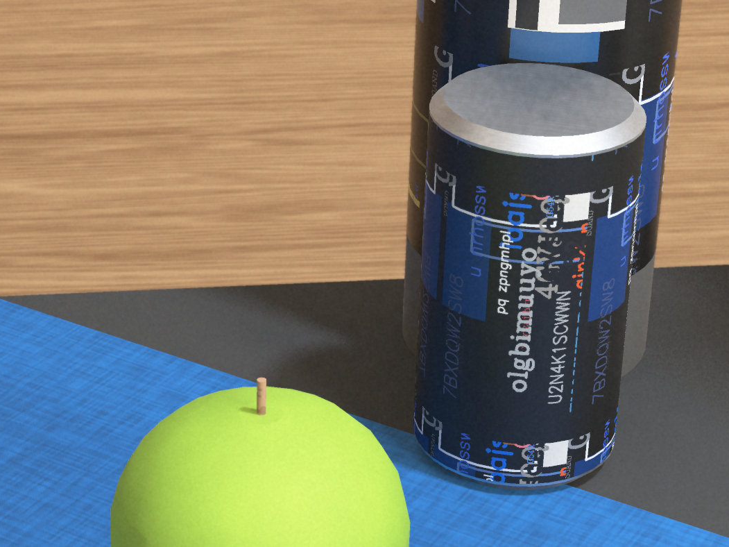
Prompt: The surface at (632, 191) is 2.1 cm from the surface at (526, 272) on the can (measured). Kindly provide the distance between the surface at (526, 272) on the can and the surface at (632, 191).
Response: 2.1 cm

